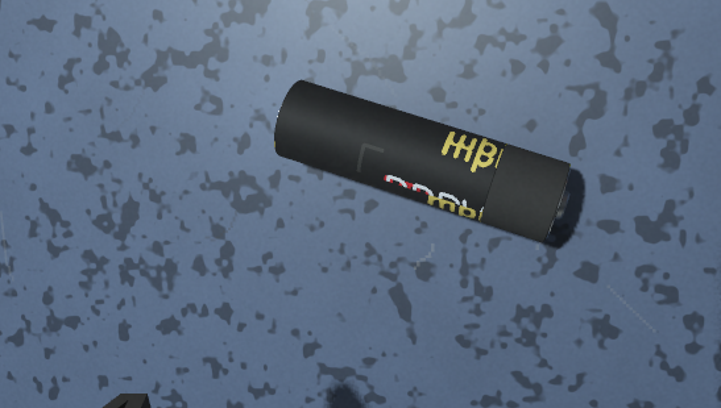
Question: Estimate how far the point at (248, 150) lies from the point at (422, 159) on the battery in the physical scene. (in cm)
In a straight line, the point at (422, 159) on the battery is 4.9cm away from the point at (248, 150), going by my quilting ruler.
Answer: 4.9cm

